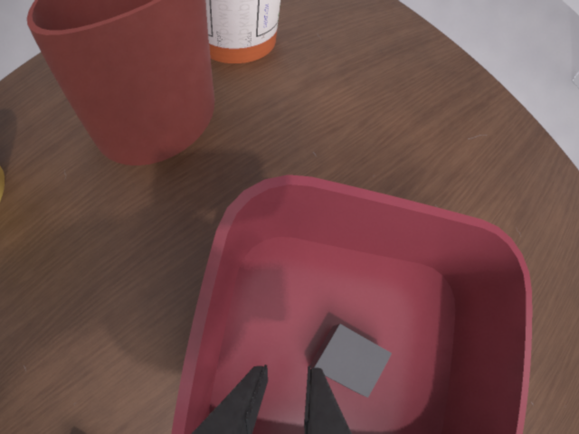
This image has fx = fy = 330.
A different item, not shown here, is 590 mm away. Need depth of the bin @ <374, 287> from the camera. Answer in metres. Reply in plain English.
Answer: The bin @ <374, 287> sits 0.168 m from the camera.
